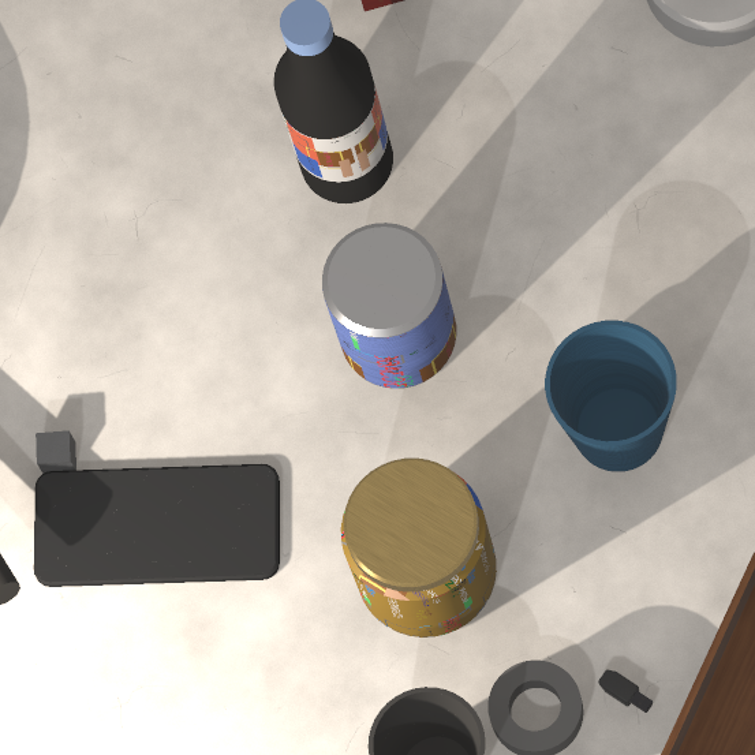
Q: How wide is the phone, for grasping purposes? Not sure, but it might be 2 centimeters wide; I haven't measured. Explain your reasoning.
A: Depth ≈ 285.5 cm
Opposite edges: (155, 467), (158, 582)
Span in the image = √((158 − 155)² + (582 − 467)²) = 115 px
Focal length ≈ 4570 px
Actual span = depth × span in the image / focal length = 285.5 × 115 / 4570 = 7.2 cm
